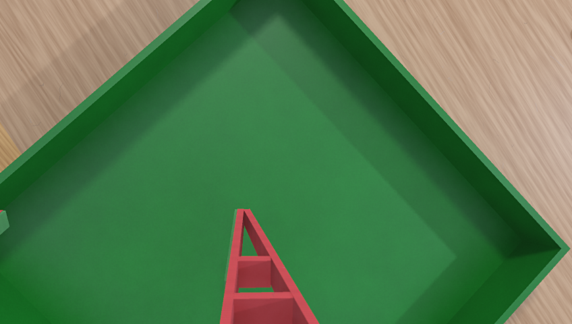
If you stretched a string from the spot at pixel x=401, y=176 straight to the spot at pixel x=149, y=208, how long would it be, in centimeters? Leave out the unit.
13.3
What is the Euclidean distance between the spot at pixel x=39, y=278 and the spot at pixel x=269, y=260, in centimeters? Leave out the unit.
16
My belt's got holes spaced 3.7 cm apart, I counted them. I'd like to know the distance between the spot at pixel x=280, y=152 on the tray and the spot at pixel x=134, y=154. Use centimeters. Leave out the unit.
7.4
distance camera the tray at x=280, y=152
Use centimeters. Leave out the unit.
21.8
